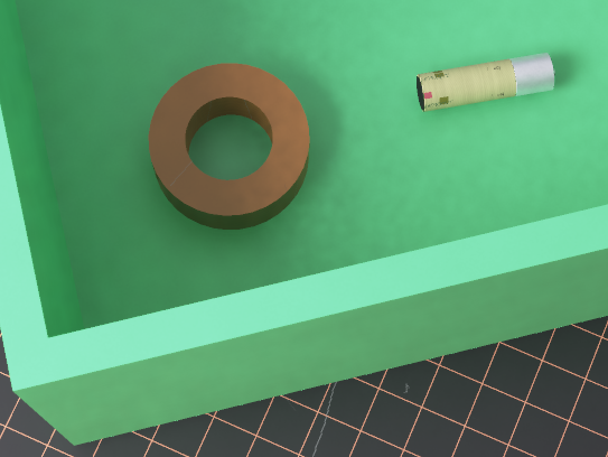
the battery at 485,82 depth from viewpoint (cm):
54
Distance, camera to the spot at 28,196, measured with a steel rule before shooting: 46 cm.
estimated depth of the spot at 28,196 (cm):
46
